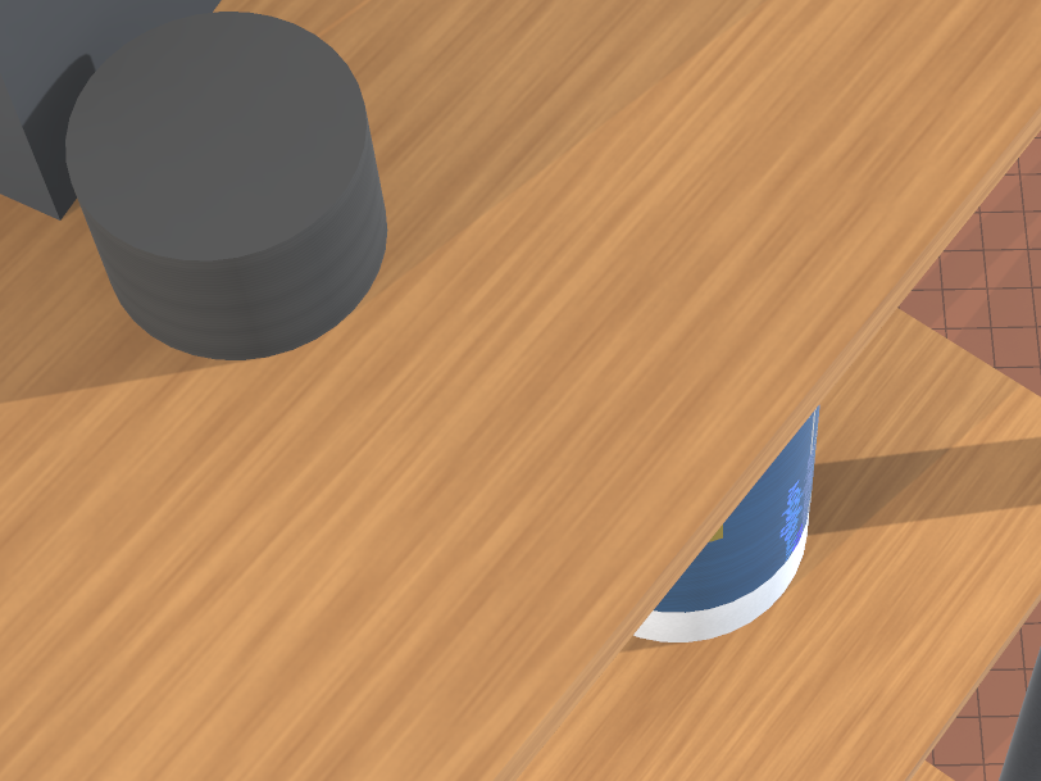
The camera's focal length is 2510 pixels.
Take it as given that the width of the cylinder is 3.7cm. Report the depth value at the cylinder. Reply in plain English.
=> The depth is 32cm.
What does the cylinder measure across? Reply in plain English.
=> Based on your figure, 3.7cm.
